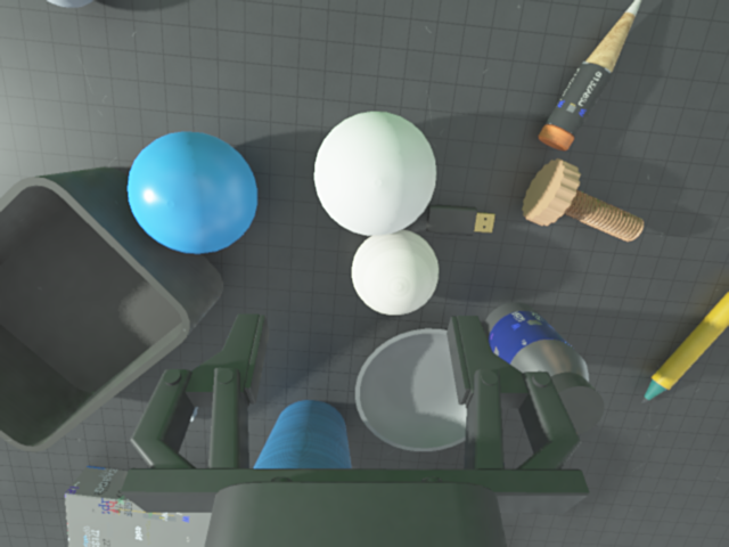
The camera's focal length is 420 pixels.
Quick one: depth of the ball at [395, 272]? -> roughly 23.1 centimetres
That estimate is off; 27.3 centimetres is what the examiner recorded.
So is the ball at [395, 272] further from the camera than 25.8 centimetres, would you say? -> yes
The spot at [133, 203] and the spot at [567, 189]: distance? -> roughly 27.3 centimetres
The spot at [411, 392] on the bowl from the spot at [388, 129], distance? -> roughly 23 centimetres
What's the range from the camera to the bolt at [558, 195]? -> roughly 27.5 centimetres
